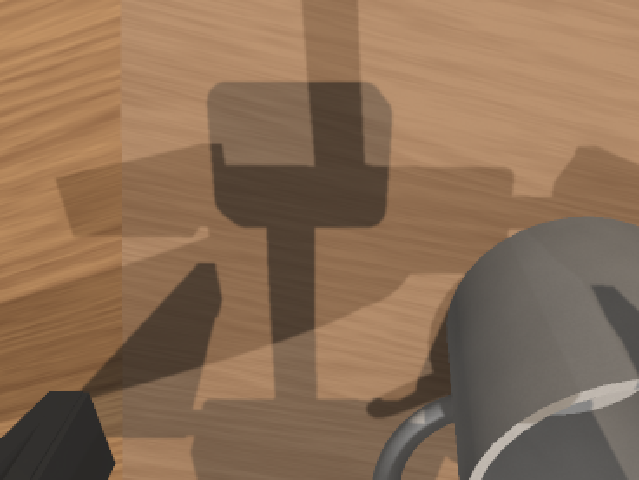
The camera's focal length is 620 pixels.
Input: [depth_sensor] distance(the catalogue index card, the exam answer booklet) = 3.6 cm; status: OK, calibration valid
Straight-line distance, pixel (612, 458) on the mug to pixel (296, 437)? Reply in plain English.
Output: Estimated: 12.7 cm.
